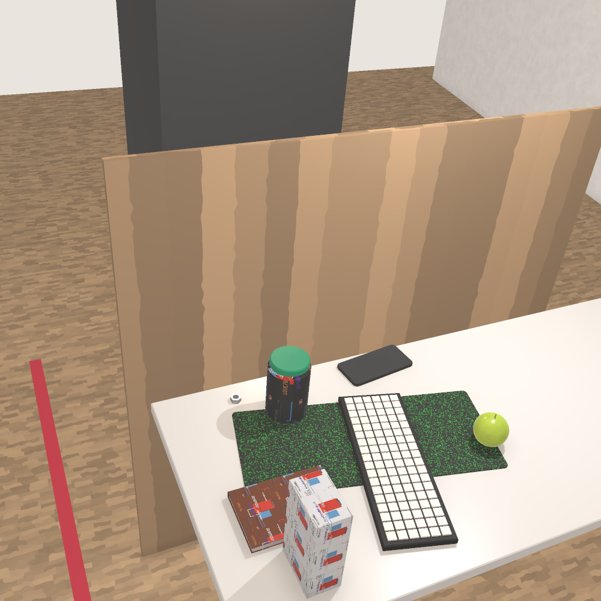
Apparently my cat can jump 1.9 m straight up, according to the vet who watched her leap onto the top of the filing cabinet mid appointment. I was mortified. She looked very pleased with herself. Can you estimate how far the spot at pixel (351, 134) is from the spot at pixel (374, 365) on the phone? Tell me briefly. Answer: Roughly 0.5 m in a straight line.
